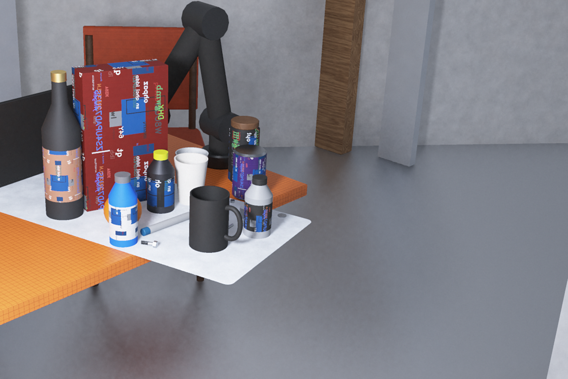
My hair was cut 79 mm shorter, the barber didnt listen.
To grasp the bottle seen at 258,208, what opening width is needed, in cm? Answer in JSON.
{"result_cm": 6}

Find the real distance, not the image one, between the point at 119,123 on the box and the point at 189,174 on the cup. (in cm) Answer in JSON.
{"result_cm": 18}

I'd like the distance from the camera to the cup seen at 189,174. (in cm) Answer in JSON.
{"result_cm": 178}

